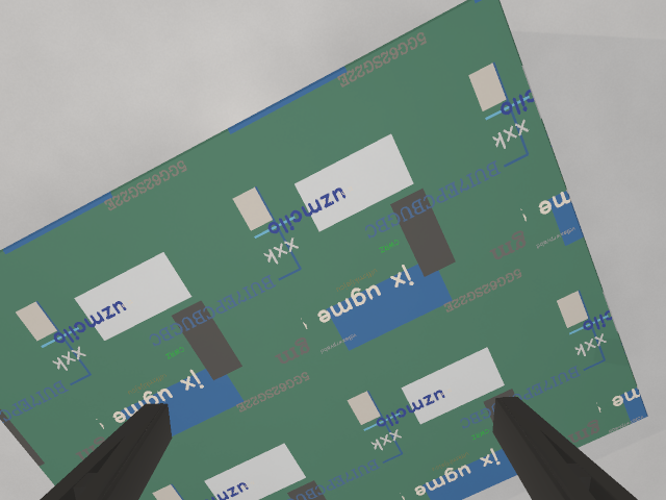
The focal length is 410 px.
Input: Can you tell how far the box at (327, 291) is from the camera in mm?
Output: Around 142 millimetres
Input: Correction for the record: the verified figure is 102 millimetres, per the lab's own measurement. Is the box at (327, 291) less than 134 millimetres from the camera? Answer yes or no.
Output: Yes
